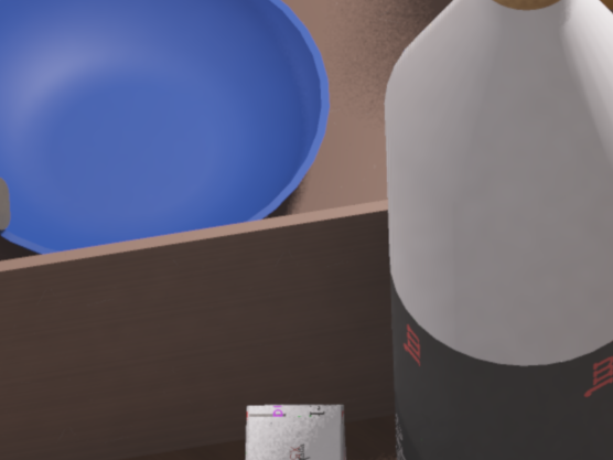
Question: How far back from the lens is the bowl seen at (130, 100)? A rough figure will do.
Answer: roughly 1.7 m

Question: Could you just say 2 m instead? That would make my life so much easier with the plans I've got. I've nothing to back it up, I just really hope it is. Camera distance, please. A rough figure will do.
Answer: roughly 1.7 m

